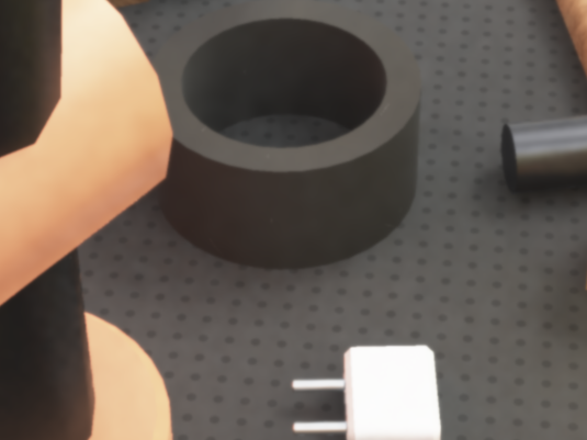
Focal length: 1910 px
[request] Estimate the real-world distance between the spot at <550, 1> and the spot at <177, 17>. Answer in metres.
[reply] 0.16 m
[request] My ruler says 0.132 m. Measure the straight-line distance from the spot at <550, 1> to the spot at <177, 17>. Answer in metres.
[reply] The stated value is 0.132 m.
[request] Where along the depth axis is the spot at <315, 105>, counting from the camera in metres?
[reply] 0.627 m.
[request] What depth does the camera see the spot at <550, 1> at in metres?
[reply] That's 0.676 m.
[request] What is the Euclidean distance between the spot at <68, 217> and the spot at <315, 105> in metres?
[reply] Straight line: 0.215 m.
